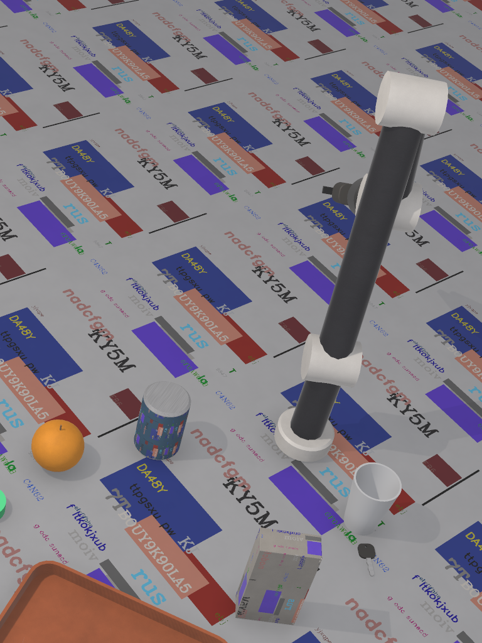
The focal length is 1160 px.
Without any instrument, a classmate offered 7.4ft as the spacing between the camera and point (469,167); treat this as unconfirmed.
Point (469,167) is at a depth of 8.7ft.
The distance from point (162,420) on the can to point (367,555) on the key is 1.2ft.
